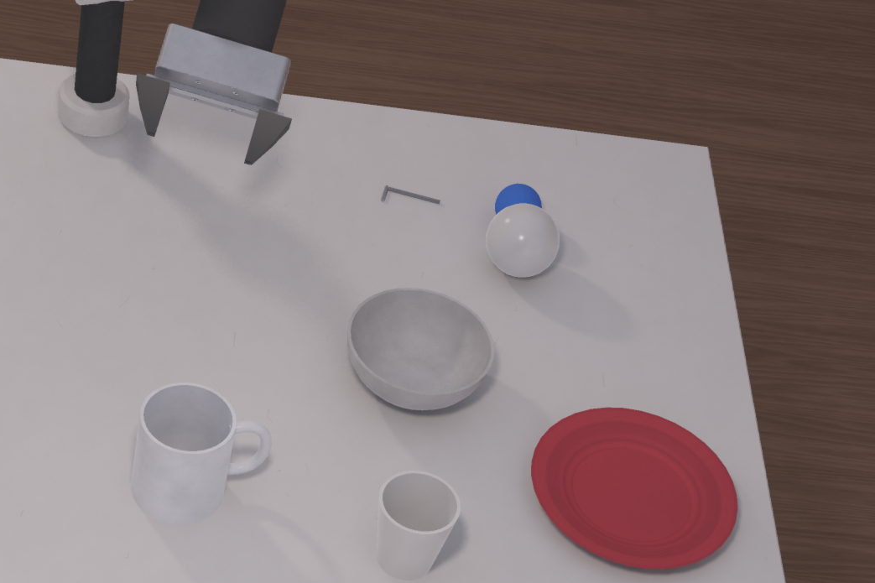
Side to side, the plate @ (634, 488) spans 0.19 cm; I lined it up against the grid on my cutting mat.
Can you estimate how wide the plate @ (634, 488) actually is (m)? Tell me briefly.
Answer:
Roughly 0.19 m. The 0.19 cm figure must have the wrong number or unit.
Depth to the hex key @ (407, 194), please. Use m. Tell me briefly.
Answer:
Roughly 2.19 m.
